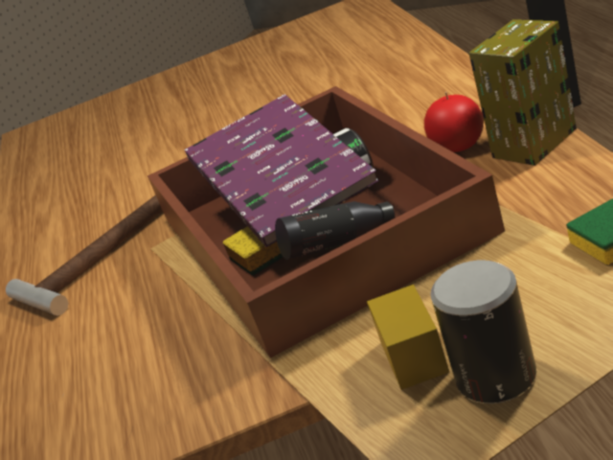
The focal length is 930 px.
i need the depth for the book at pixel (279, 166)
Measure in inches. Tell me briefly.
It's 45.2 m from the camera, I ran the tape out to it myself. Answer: That 45.2 m doesn't fit this picture. I'd estimate 45.2 inches.
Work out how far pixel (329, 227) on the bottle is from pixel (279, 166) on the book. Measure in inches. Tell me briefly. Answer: Around 5.9 inches.
